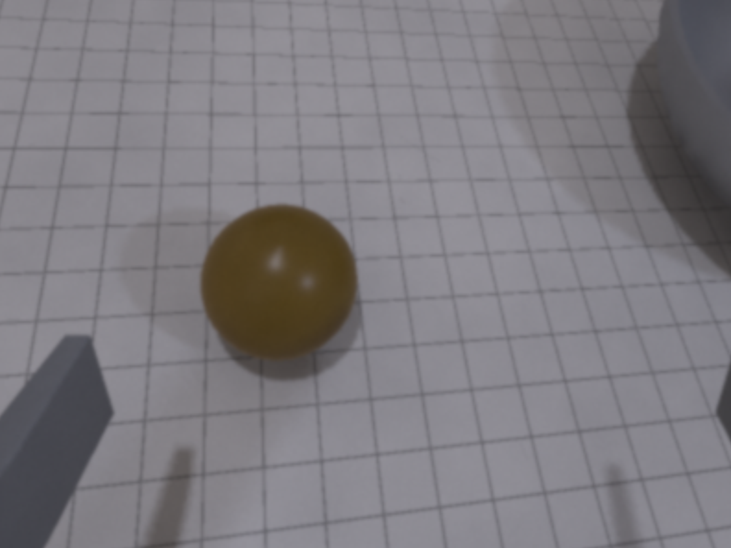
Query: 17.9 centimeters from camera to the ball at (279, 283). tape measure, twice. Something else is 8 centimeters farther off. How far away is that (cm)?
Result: It works out to 25.9 centimeters.
